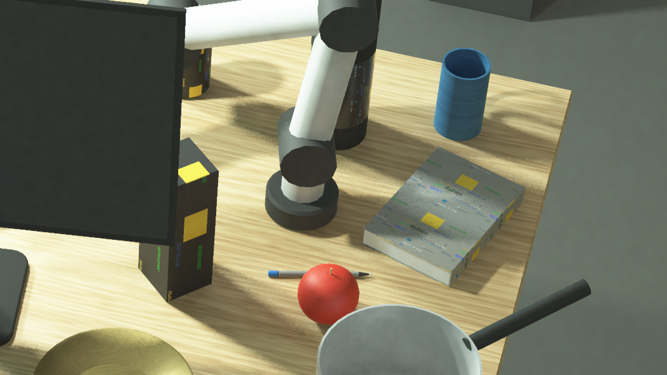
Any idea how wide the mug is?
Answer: 6 cm.
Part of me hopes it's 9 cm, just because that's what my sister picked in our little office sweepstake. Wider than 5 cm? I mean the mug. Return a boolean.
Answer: True
